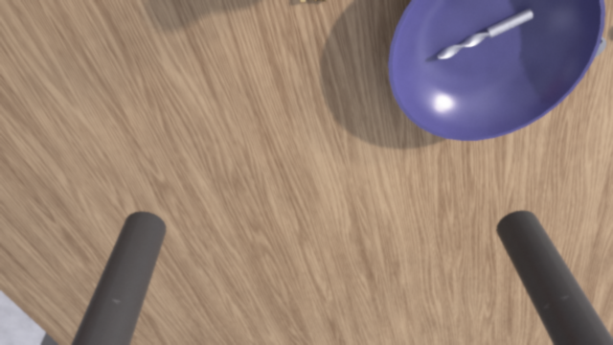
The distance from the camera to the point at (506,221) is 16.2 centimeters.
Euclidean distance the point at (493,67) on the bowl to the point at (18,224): 66.4 centimeters
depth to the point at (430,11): 47.5 centimeters
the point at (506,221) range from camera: 16.2 centimeters
